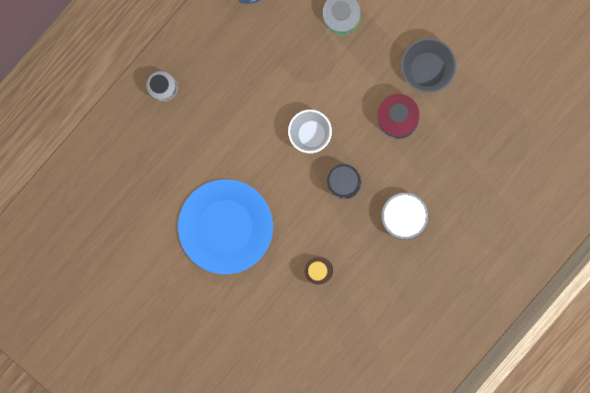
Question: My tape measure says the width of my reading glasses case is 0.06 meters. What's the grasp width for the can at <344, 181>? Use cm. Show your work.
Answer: Distance from the camera: about 424.4 cm
Edges: (331, 169), (356, 193)
Span in the image = sqrt((356 - 331)^2 + (193 - 169)^2) = 35 px
Focal length: about 2690 px
True span = distance from the camera * span in the image / focal length = 424.4 * 35 / 2690 = 5.5 cm
